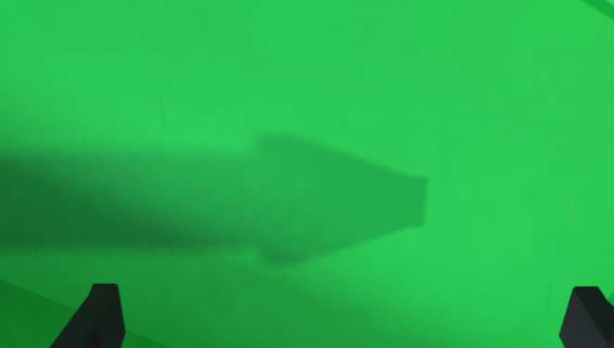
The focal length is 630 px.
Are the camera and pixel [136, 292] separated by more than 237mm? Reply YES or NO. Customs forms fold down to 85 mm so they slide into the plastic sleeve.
NO

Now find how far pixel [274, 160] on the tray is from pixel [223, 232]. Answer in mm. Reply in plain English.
Just about 29mm.

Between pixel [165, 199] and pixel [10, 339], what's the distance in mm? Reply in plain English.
I'd say 61mm.

